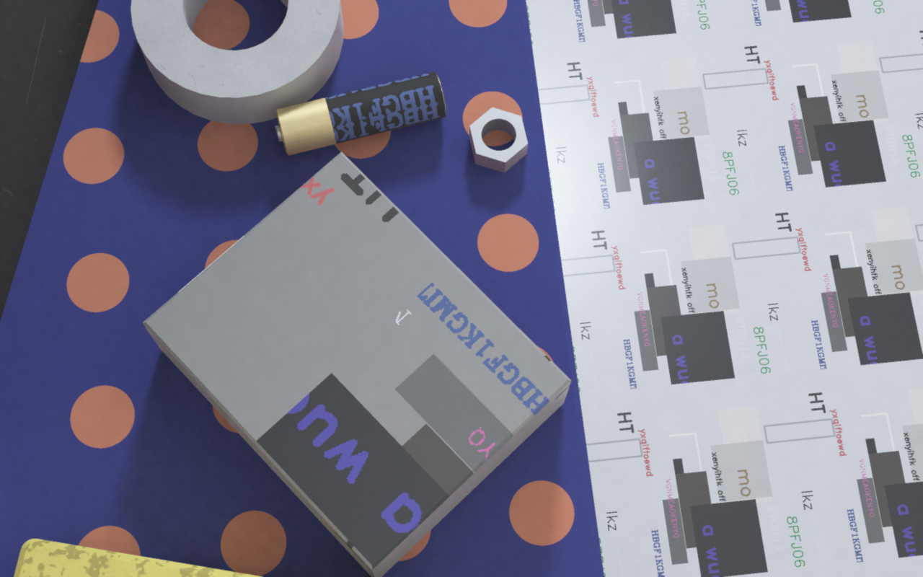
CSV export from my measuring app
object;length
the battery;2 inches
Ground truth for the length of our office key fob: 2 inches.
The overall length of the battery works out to 2 inches.
